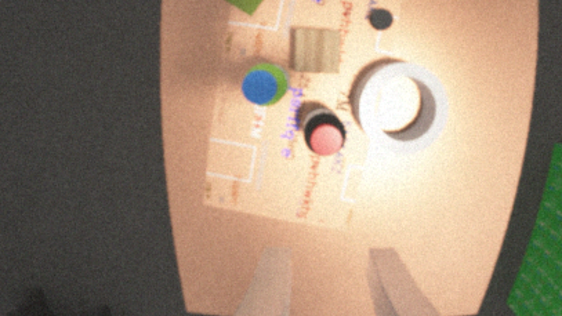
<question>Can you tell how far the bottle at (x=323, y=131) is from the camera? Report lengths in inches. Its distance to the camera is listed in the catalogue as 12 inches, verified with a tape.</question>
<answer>12</answer>
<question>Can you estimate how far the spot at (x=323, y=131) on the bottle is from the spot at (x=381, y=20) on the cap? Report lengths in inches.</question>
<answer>6.2</answer>
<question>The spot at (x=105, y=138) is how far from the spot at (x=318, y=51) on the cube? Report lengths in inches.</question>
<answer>44.3</answer>
